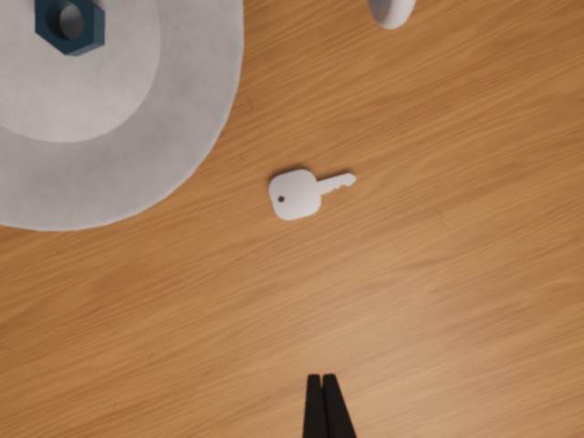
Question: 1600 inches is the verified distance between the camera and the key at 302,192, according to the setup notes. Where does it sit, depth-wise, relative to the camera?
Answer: I think there's been a mix-up: it looks like 9.2 inches, not 1600 inches.

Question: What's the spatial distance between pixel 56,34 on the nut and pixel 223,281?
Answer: 6 inches

